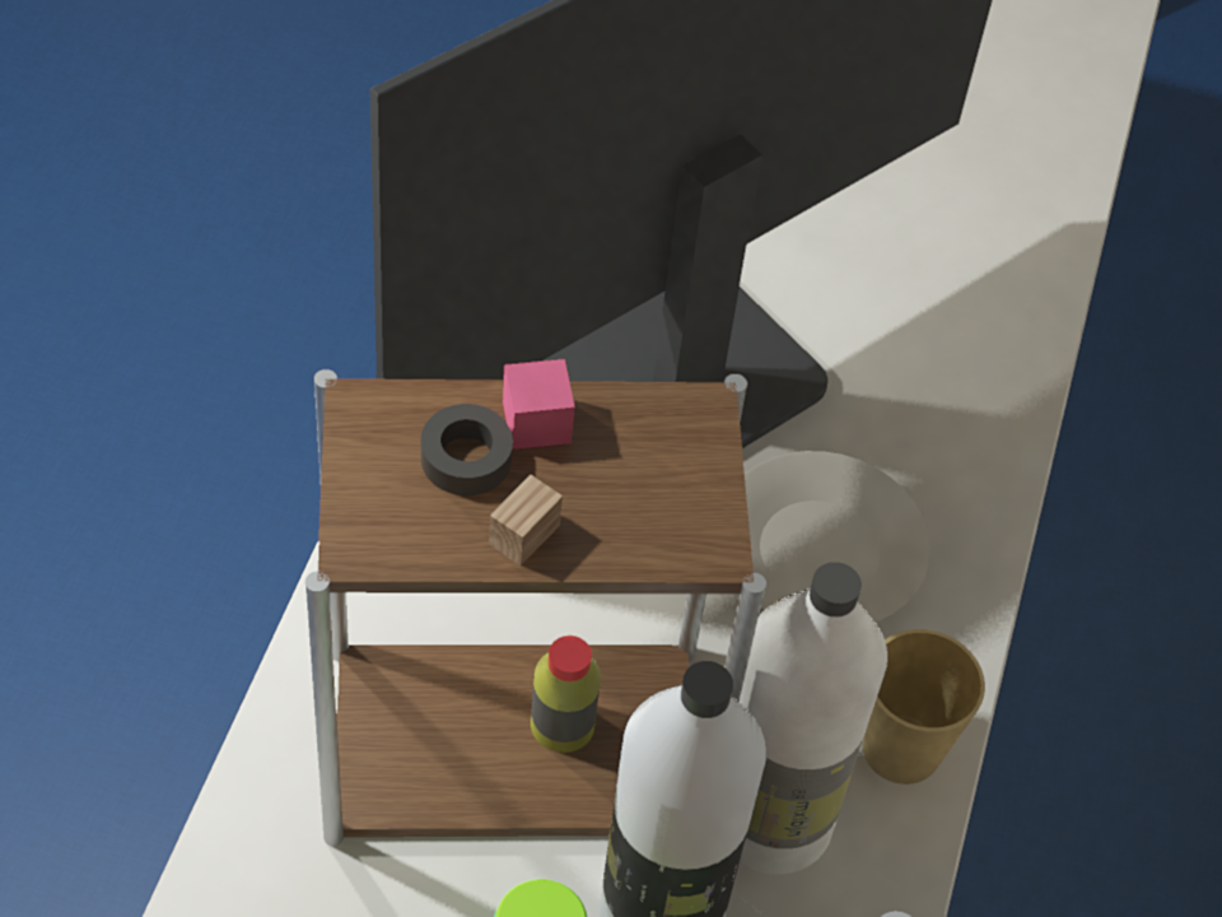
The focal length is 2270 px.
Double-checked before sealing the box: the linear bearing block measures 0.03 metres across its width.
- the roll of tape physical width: 0.06 metres
